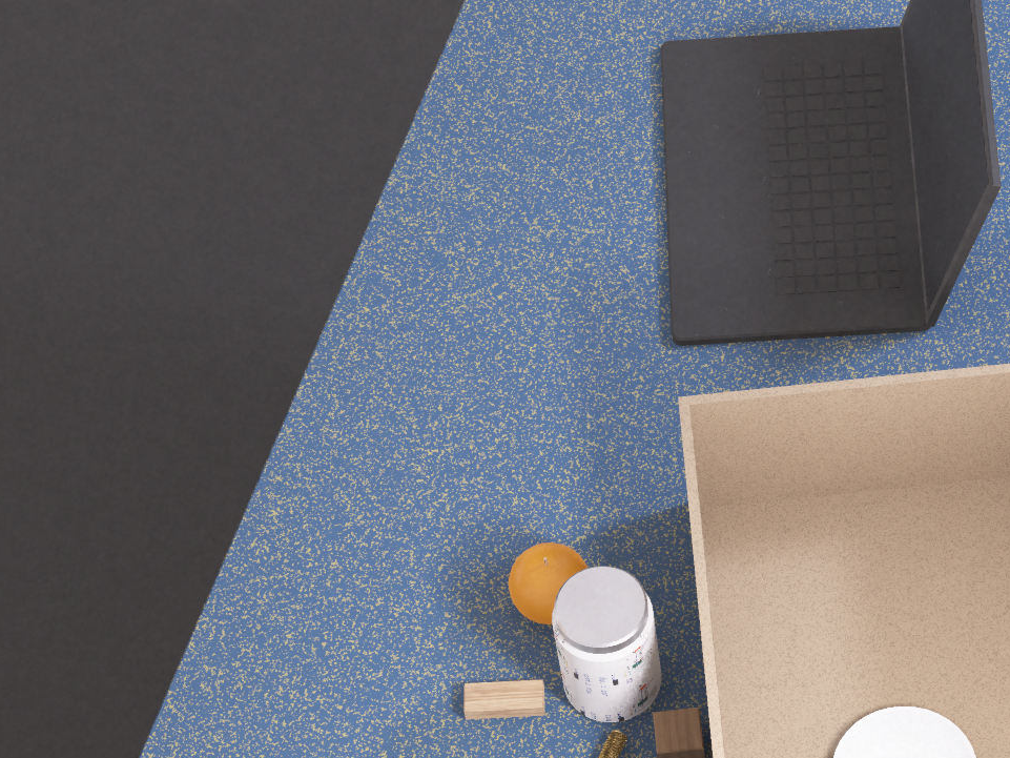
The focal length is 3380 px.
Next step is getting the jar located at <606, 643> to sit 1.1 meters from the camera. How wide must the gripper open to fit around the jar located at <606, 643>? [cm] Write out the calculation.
Depth ≈ 277.6 cm
Opposite edges: (557, 651), (656, 637)
Span in the image = √((656 - 557)² + (651 - 637)²) = 100 px
Physical span = depth · span in the image / focal length = 277.6 · 100 / 3380 = 8.2 cm
